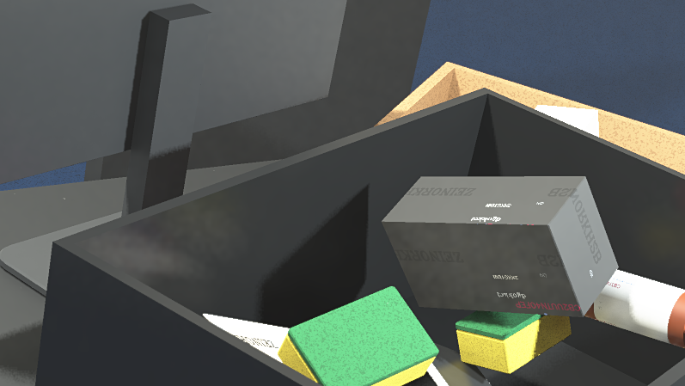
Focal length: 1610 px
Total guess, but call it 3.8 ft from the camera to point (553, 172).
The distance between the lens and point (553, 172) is 5.2 ft.
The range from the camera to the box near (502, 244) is 4.4 ft.
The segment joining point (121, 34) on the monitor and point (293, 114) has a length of 4.9 ft.
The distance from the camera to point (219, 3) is 5.1 ft.
